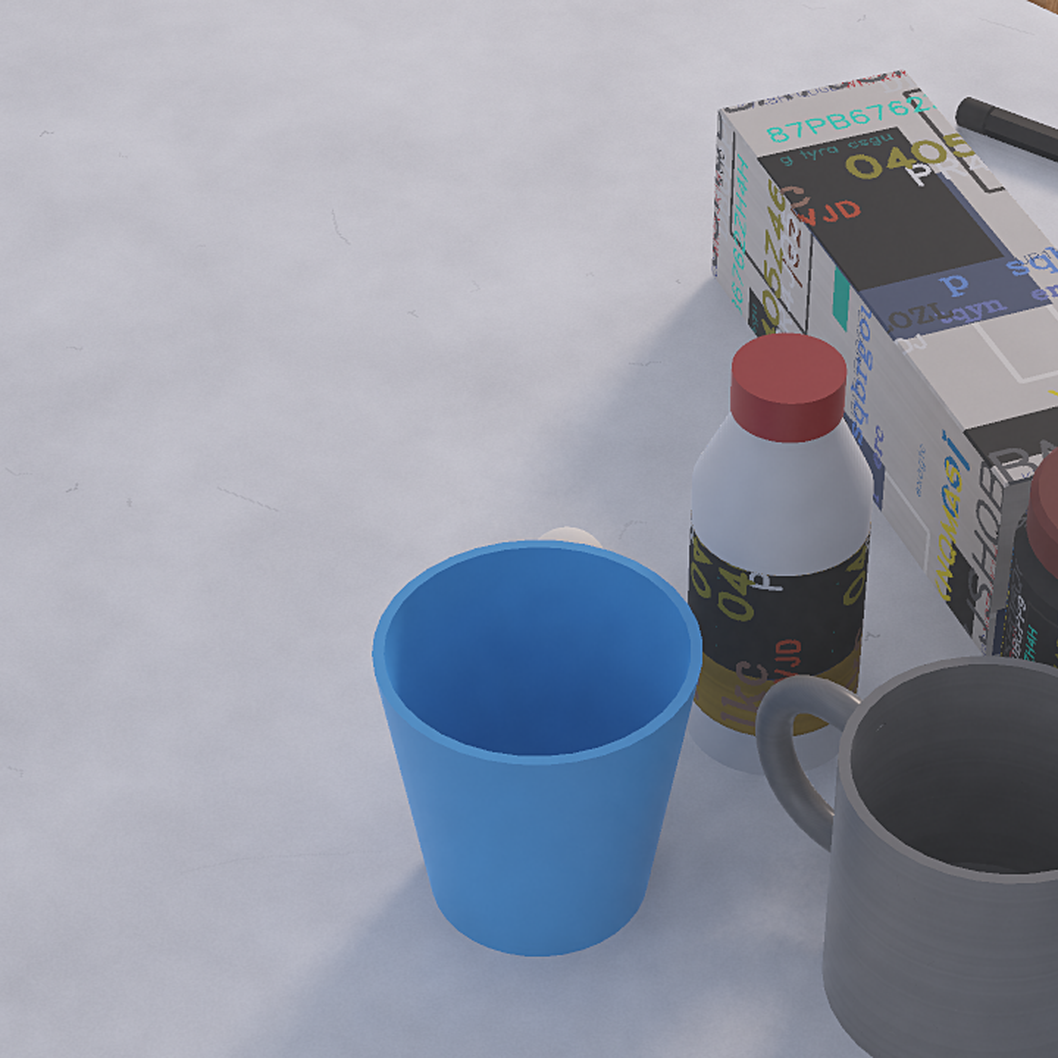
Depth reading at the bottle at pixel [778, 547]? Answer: Approx. 85.8 centimetres
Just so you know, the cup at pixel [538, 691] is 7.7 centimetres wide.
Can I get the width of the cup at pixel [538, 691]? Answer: 7.7 centimetres
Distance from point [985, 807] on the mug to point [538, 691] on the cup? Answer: Approx. 12.4 centimetres
